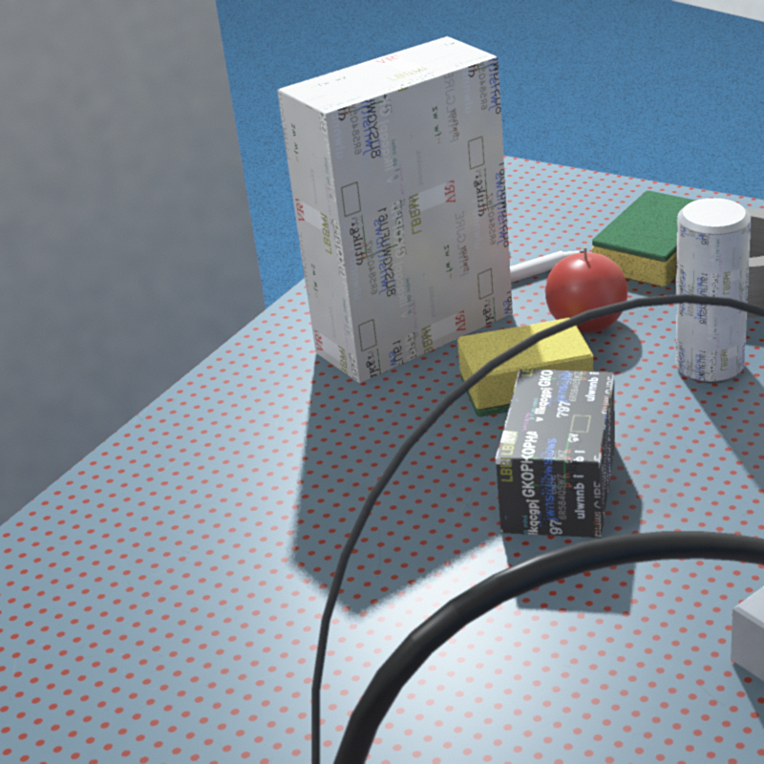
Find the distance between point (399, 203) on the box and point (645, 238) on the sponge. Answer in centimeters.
25.4 cm
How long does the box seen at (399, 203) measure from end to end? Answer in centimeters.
23.1 cm
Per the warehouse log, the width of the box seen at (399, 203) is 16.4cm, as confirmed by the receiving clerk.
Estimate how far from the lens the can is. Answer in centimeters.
107 cm
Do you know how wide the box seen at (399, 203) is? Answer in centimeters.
16.4 cm
